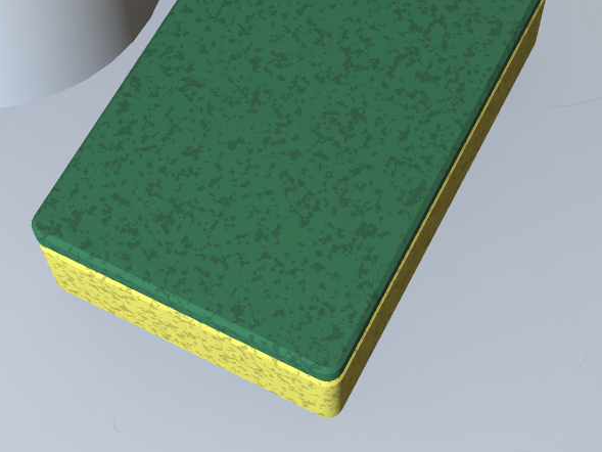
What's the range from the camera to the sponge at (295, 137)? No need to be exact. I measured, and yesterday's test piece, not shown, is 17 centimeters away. 27 centimeters.
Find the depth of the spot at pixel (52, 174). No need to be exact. 30 centimeters.
